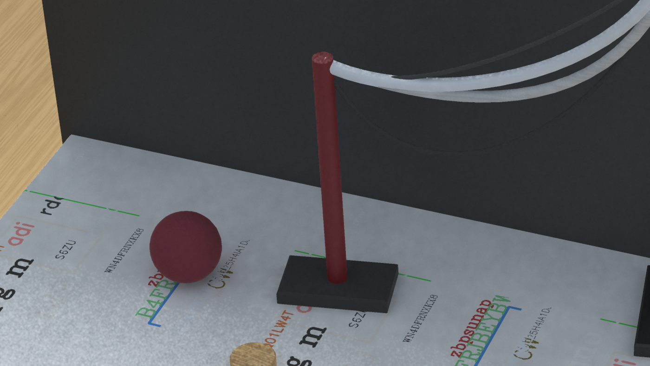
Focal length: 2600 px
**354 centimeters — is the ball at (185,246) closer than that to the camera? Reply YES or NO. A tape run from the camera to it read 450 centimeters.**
NO

